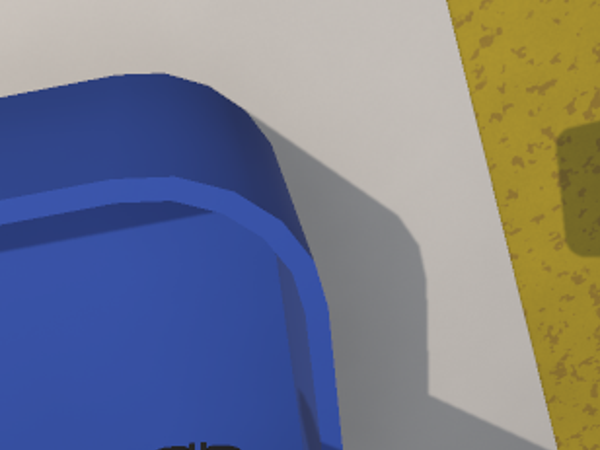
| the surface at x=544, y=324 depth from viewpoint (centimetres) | 22.6 |
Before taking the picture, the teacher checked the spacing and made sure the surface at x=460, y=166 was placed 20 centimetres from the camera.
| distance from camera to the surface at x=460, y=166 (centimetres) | 20 |
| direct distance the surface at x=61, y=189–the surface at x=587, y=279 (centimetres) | 15.1 |
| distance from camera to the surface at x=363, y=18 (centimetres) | 17.9 |
